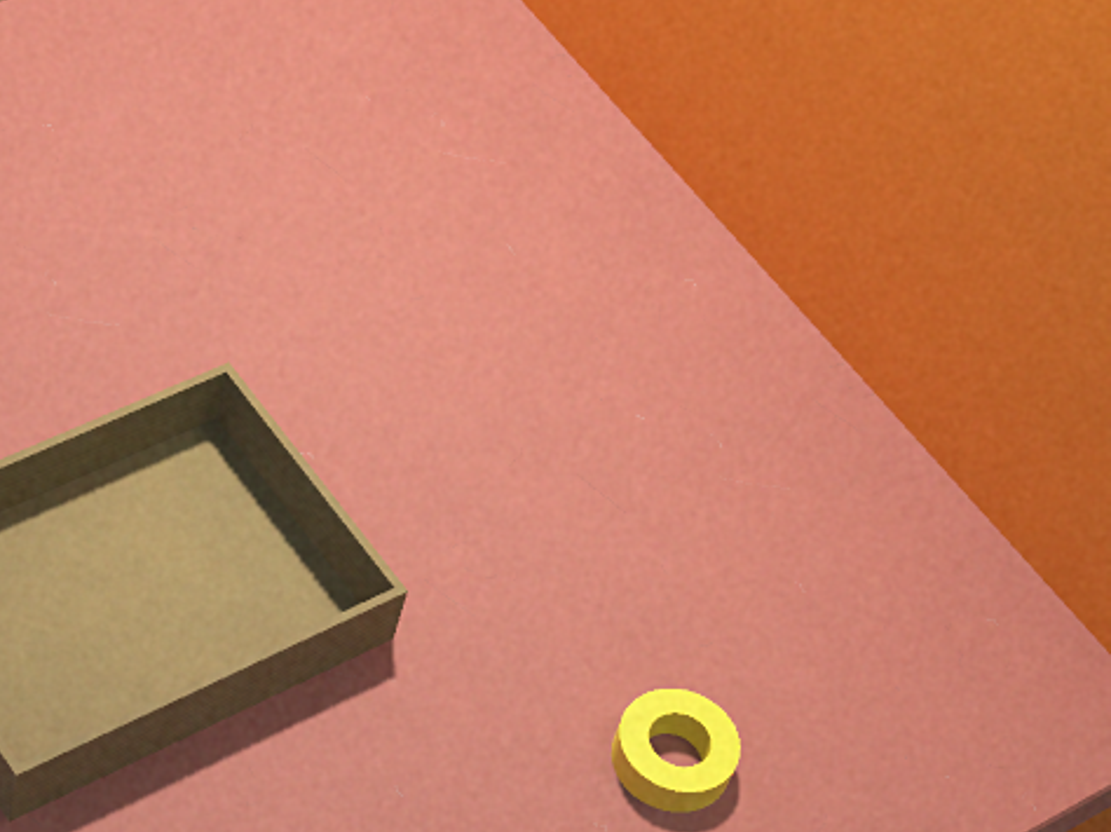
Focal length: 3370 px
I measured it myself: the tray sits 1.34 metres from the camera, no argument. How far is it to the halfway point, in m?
0.67 metres

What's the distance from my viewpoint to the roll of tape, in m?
1.31 metres

